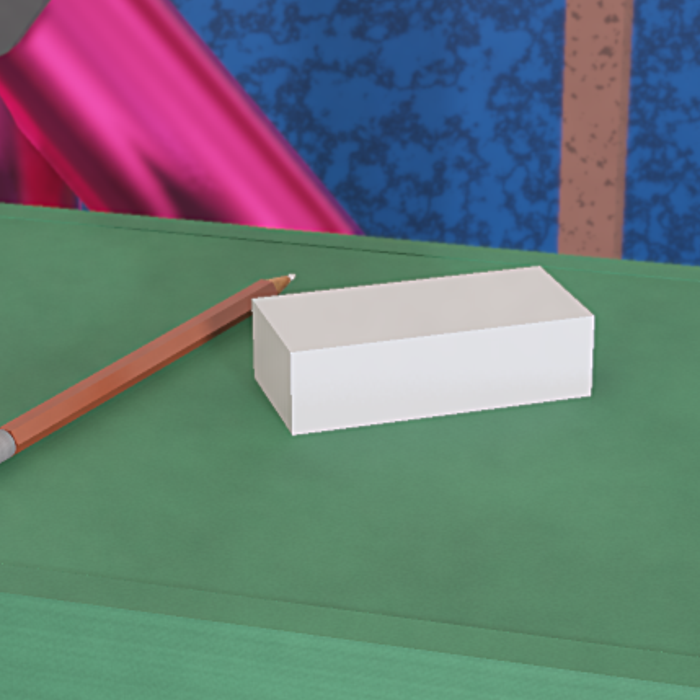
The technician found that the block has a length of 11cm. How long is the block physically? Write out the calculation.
Physical size ≈ 11.0 cm (from the question)
No estimate is needed, so the answer is 11.0 cm.
